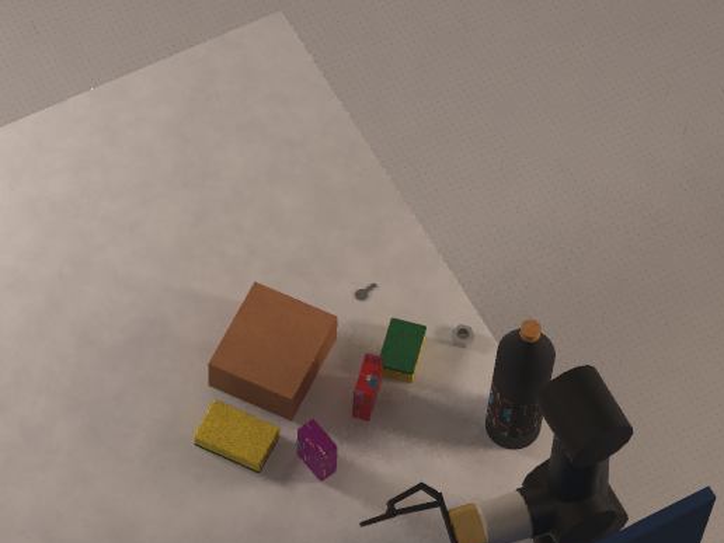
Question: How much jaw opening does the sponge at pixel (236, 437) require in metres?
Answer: 0.08 m

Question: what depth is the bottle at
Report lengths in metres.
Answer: 4.02 m

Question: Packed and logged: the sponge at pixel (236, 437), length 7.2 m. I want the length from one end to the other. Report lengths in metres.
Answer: That 7.2 m doesn't fit this picture. I'd estimate 0.12 m.

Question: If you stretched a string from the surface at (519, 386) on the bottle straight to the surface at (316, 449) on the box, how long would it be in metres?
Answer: 0.33 m

